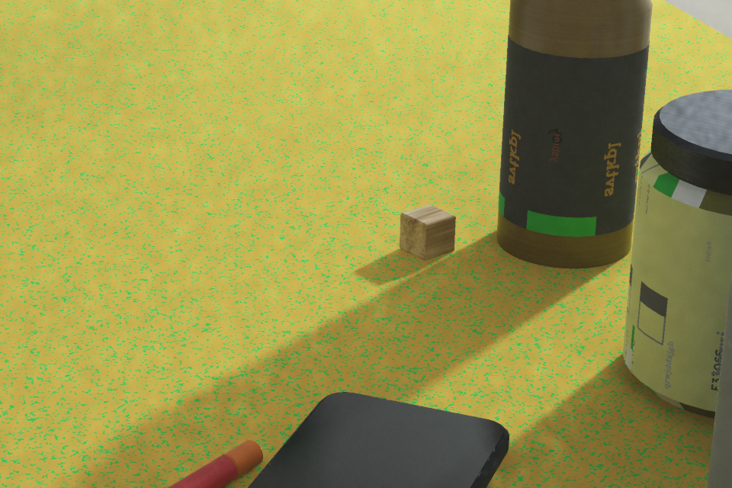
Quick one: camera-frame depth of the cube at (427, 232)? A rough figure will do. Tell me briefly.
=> Roughly 77 cm from the viewpoint.
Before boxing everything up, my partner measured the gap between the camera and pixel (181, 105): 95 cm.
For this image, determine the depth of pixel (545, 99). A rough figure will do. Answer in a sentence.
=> It's 74 cm away.
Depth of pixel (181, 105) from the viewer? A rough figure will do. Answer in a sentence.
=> That's given as 95 cm.
